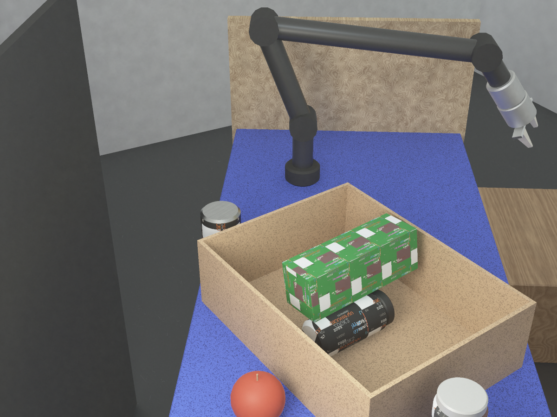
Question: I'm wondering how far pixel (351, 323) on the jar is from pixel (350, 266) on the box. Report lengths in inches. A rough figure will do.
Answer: 3 inches.

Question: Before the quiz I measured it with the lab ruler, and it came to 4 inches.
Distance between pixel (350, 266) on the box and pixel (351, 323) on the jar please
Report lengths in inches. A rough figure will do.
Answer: 4 inches.

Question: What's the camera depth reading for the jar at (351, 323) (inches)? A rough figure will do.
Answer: 53 inches.

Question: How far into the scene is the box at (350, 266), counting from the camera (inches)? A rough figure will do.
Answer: 52 inches.

